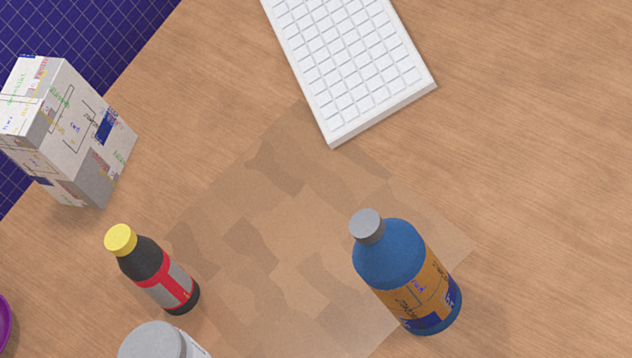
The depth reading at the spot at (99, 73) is 2.04m.
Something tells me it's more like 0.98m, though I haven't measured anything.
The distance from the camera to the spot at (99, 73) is 2.04m.
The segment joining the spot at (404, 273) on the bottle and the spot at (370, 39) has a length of 0.38m.
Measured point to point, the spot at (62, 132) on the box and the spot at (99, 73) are 0.43m apart.
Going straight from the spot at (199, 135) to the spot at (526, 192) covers 0.41m.
